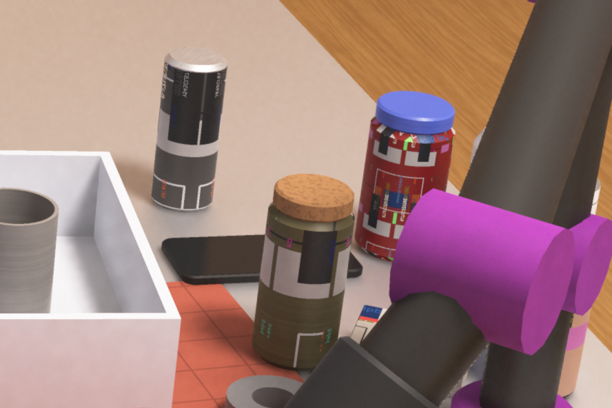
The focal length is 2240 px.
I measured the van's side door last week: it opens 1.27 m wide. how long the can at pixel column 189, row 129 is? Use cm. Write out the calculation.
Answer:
Depth ≈ 189.6 cm
Opposite edges: (181, 212), (197, 47)
Span in the image = √((197 − 181)² + (212 − 47)²) = 166 px
Real span = depth × span in the image ÷ focal length = 189.6 × 166 ÷ 2240 = 14.1 cm
